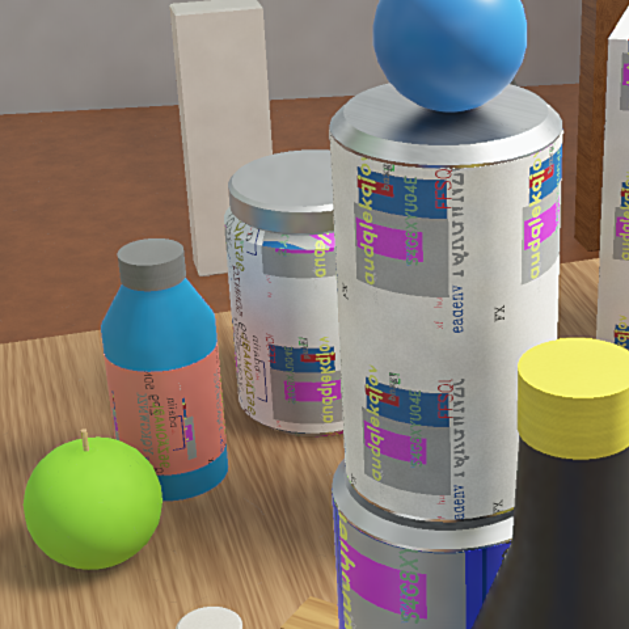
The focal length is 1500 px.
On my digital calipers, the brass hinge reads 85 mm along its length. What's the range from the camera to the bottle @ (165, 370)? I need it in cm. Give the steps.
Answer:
Physical span ~ 12.6 cm
Edges: (149, 238), (175, 499)
Apparent span = sqrt((175 - 149)**2 + (499 - 238)**2) = 262 px
Distance from the camera = focal length * physical span / apparent span = 1500 * 12.6 / 262 = 72.1 cm
